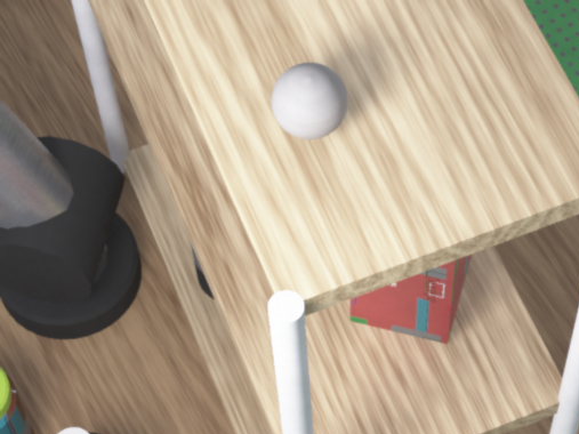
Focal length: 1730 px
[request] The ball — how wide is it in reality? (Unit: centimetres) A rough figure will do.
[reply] 4 centimeters
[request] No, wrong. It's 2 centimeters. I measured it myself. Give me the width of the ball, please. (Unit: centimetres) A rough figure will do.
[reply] 2 centimeters
